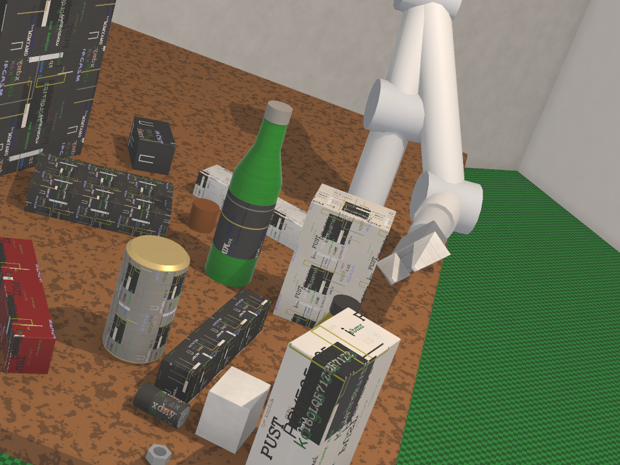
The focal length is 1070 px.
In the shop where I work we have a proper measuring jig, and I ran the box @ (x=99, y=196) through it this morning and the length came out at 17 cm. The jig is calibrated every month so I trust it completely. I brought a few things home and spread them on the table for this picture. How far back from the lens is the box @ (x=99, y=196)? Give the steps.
True size = 17.0 cm, as given
Edges: (30, 180), (171, 213)
Apparent size = √((171 - 30)² + (213 - 180)²) = 145 px
Depth = focal length × true size / apparent size = 1070 × 17.0 / 145 = 125.4 cm
